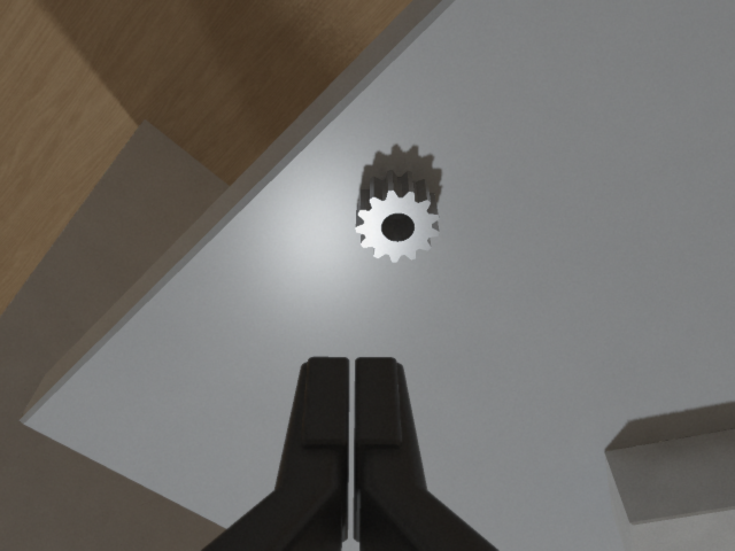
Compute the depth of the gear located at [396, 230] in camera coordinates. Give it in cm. roughly 19.7cm
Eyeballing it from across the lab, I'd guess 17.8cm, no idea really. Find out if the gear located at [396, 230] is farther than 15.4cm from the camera yes
